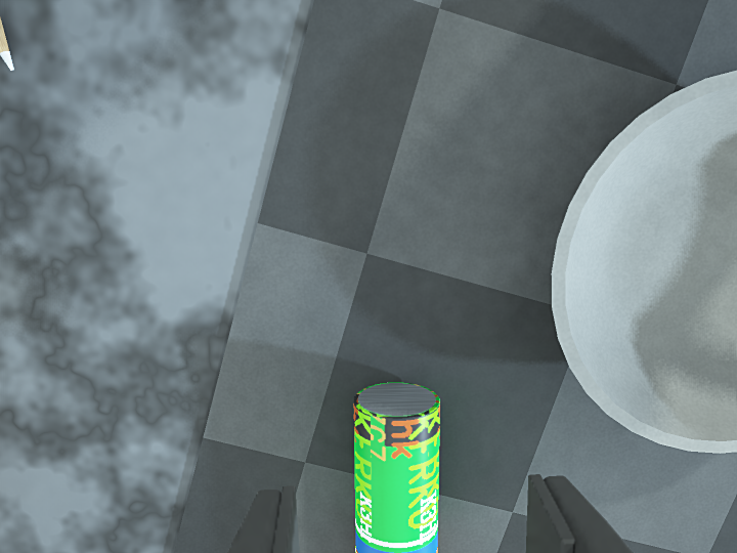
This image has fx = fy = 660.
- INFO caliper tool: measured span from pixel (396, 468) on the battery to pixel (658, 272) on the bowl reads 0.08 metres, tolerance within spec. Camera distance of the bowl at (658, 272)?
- 0.163 metres
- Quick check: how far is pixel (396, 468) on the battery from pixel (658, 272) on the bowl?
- 0.08 metres
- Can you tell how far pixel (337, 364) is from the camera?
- 0.17 metres
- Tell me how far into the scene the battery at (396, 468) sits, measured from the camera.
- 0.154 metres
